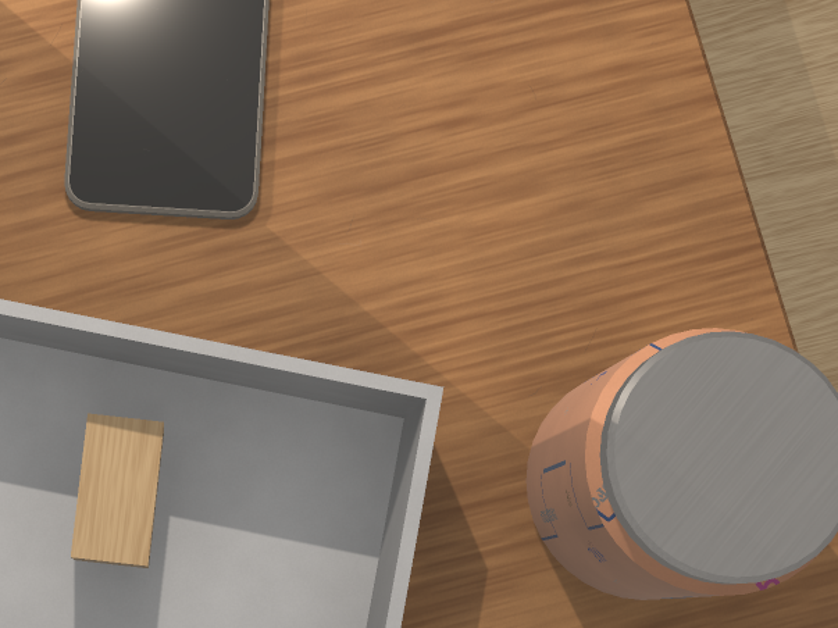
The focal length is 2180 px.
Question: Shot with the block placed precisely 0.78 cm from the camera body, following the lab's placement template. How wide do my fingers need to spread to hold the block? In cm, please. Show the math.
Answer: 0.78 cm can't be right, so I'll go by the picture.
Depth ≈ 78.3 cm
Opposite edges: (79, 486), (155, 495)
Apparent size = √((155 − 79)² + (495 − 486)²) = 77 px
Actual size = depth × apparent size / focal length = 78.3 × 77 / 2180 = 2.8 cm
